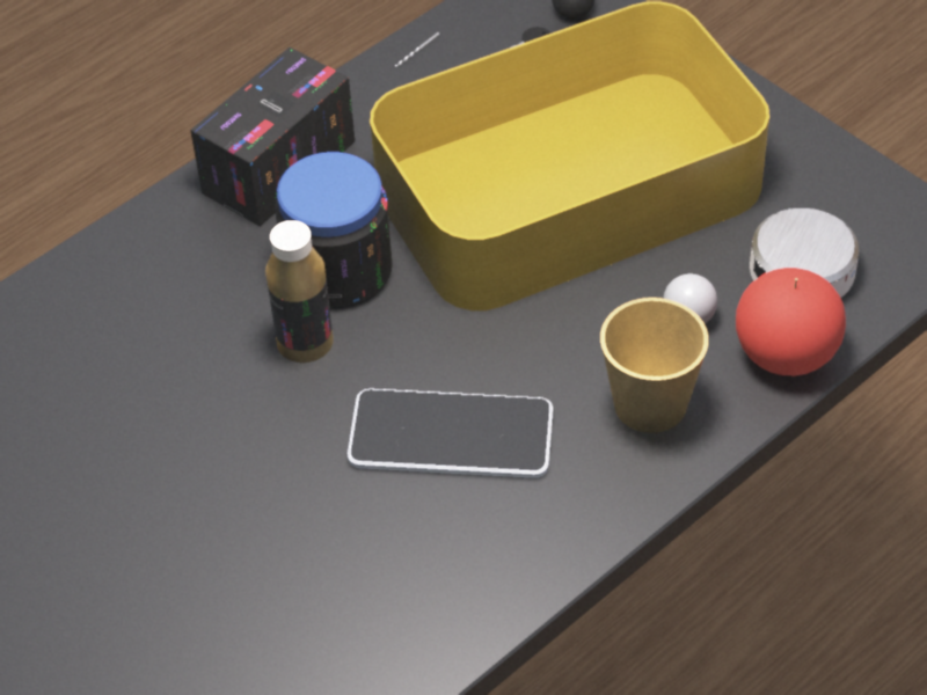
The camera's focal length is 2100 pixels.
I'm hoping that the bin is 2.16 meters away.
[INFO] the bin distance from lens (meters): 1.8
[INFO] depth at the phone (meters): 1.6
